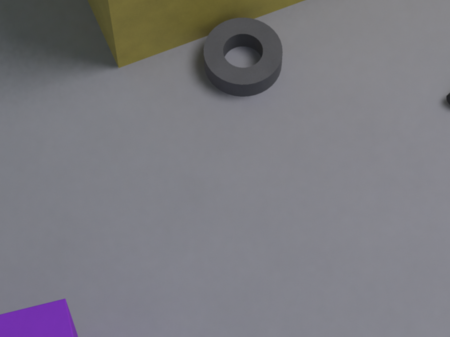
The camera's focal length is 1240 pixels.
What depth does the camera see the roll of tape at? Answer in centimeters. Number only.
98
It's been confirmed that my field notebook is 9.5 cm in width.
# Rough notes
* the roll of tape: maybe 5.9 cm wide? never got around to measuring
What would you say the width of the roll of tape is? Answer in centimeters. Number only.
6.2
